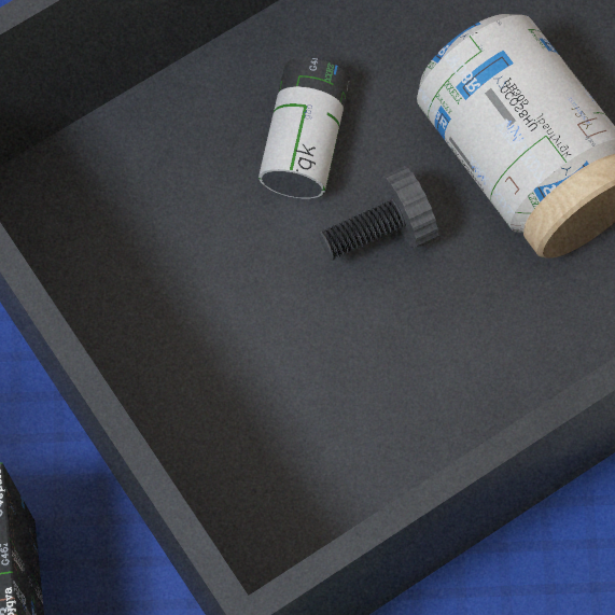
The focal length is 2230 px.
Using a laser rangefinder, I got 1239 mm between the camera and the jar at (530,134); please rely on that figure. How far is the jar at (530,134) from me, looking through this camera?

1239 mm.

